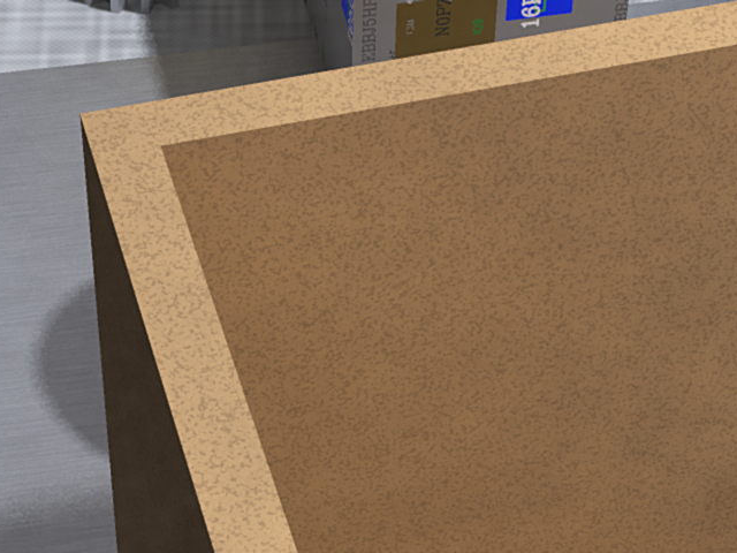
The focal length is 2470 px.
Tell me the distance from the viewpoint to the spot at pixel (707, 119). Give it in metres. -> 0.46 m
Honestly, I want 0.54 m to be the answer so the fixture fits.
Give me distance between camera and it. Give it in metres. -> 0.46 m
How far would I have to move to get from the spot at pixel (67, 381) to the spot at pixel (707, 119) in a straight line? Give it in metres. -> 0.22 m
